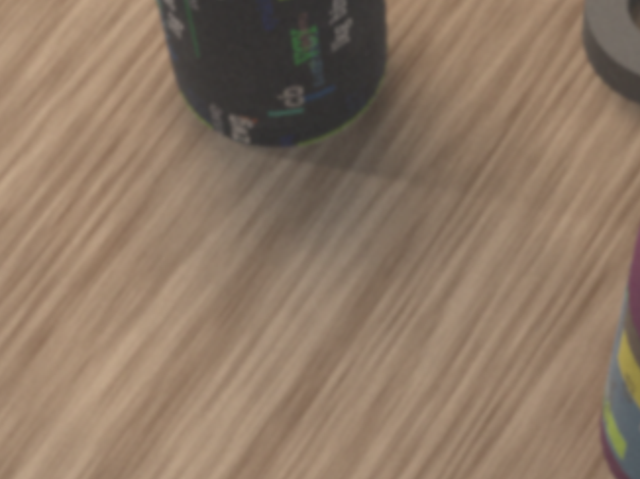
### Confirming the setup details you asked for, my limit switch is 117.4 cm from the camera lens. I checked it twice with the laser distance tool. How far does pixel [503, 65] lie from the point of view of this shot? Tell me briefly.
The depth of pixel [503, 65] is 68.2 cm.

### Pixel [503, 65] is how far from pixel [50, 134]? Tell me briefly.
Between pixel [50, 134] and pixel [503, 65], the distance is 15.6 cm.

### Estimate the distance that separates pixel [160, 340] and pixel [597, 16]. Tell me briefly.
The straight-line distance between pixel [160, 340] and pixel [597, 16] is 18.2 cm.

